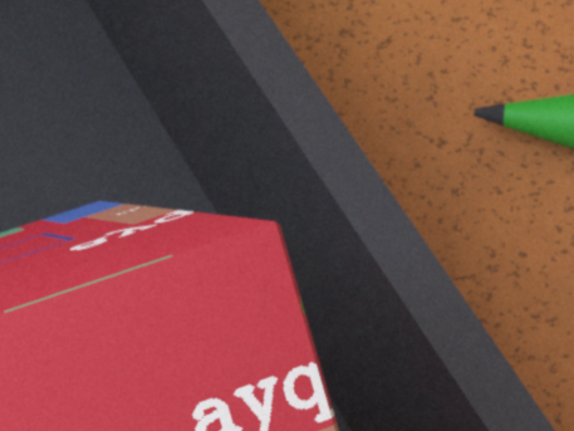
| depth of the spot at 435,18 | 62 cm |
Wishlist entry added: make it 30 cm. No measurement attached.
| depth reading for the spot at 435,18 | 62 cm |
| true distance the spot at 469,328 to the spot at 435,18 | 18 cm |
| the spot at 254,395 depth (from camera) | 36 cm |
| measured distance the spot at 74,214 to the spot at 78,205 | 13 cm |
